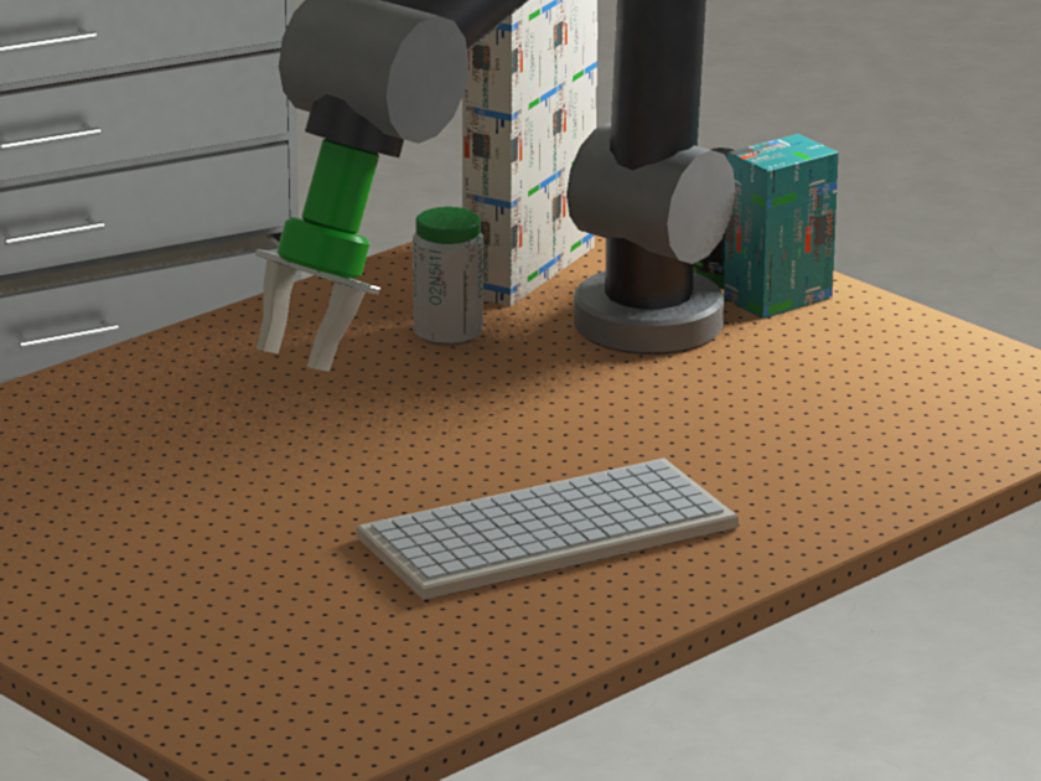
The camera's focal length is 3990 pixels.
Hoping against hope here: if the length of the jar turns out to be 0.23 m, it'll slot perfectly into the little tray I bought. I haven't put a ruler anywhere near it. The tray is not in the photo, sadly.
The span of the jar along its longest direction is 0.13 m.
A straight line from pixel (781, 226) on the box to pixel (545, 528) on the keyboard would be 0.55 m long.
